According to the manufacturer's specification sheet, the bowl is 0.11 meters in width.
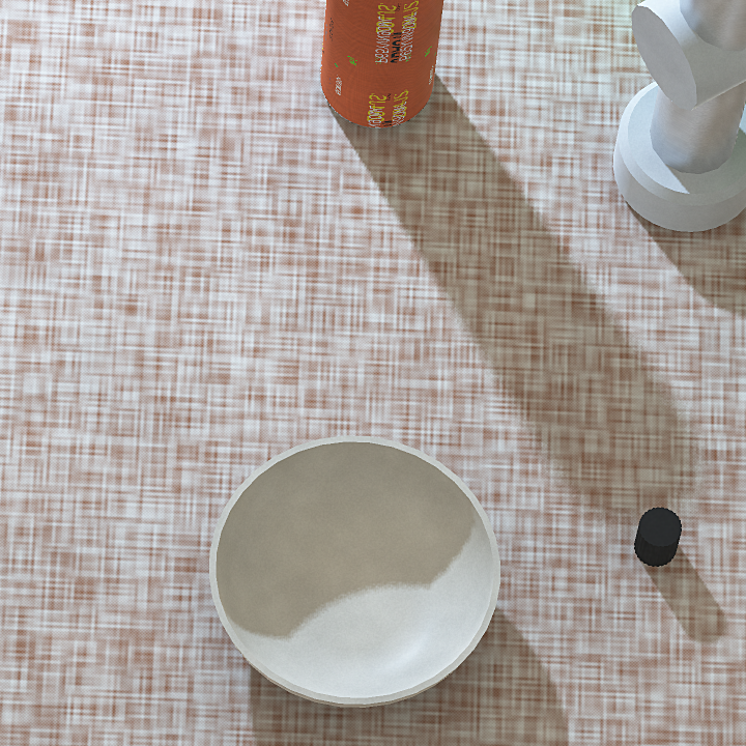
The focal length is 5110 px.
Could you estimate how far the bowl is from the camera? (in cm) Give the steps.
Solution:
Real size = 11.0 cm, as given
Opposite edges: (209, 571), (499, 571)
Size in pixels = 499 - 209 = 290 px
Depth = focal length * real size / size in pixels = 5110 * 11.0 / 290 = 193.8 cm
